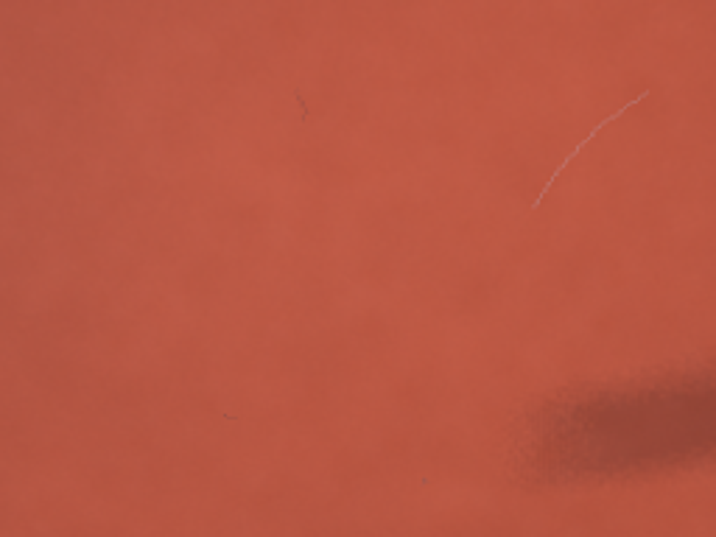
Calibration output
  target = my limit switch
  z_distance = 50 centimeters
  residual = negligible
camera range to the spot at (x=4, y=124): 10 centimeters
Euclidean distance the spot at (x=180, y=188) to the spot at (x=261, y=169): 1 centimeter
